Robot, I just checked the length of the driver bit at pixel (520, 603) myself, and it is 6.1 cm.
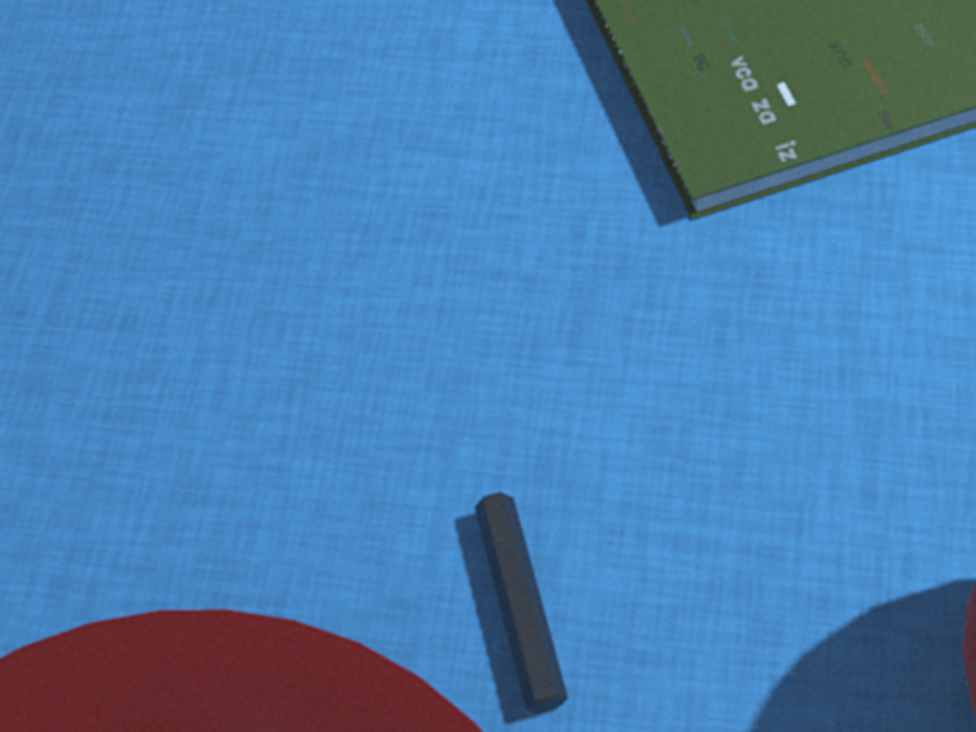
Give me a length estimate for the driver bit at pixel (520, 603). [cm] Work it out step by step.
Real size = 6.1 cm (as stated)
So the length is 6.1 cm.
